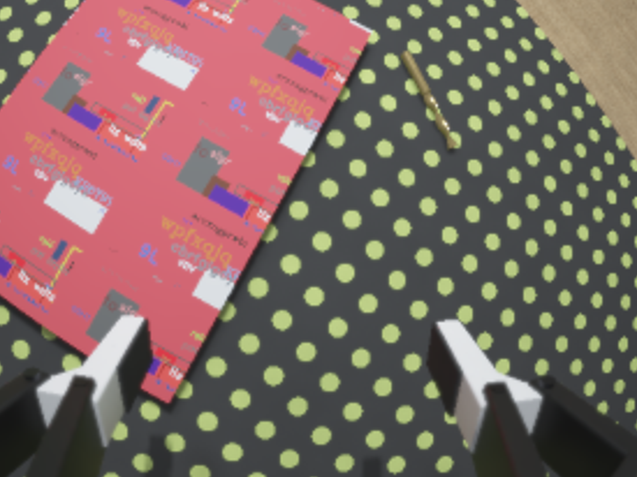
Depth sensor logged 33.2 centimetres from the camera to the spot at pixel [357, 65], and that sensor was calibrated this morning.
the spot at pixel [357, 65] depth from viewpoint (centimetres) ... 33.2
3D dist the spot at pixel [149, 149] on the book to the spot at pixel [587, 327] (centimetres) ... 34.2
